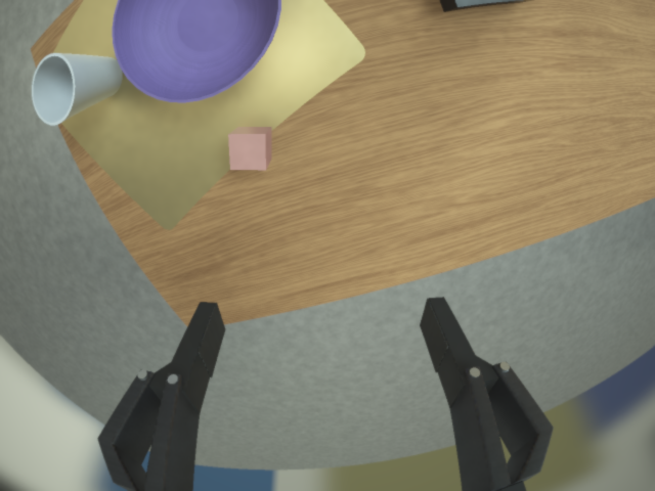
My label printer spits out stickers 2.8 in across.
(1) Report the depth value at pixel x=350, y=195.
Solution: 15 in
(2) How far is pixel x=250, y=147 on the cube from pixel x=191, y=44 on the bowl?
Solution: 6 in
